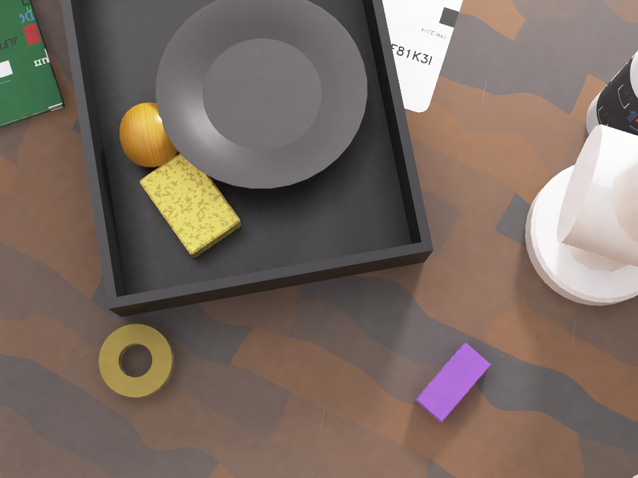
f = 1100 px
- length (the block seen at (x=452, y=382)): 0.073 m
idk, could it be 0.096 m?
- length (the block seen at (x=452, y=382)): 0.073 m
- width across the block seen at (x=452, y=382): 0.033 m
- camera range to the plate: 1.06 m
